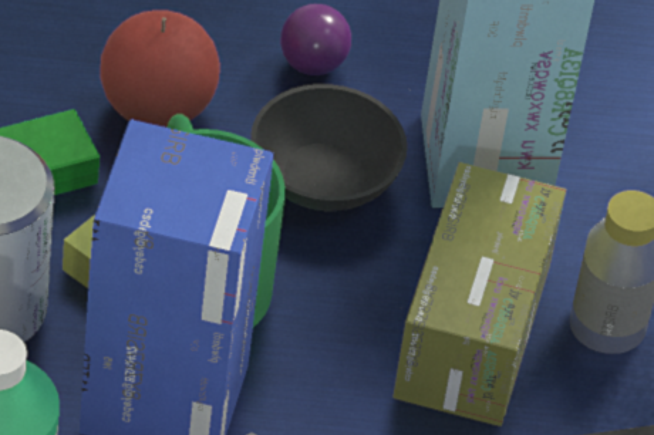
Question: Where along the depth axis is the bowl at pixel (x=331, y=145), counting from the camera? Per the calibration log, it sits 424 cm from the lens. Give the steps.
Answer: Depth ≈ 424.0 cm (your figure)
No estimate is needed, so the answer is 424.0 cm.
